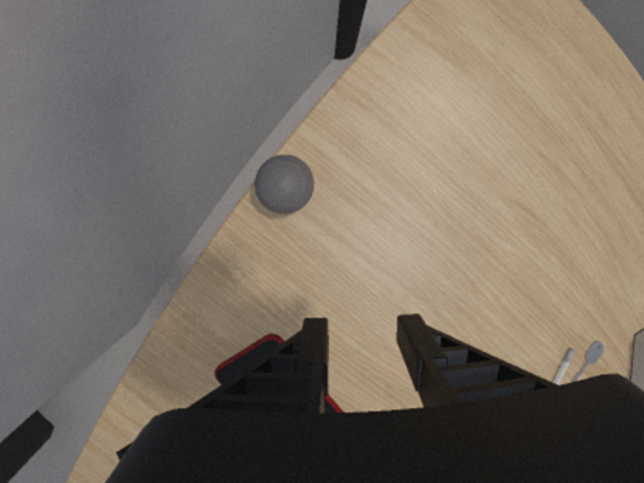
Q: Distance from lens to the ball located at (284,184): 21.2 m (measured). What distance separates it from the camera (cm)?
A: About 21.2 cm, going by the photo. Is 21.2 m a typo?
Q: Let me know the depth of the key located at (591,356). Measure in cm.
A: 27.3 cm.
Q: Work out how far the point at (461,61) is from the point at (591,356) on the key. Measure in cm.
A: 30.8 cm.
